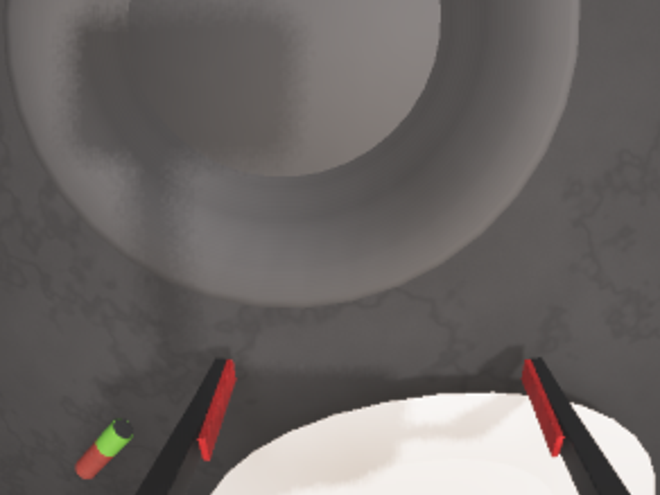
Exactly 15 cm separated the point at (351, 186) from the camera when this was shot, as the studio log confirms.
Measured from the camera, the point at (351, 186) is 15 cm away.
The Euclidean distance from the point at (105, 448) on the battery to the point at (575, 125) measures 21 cm.
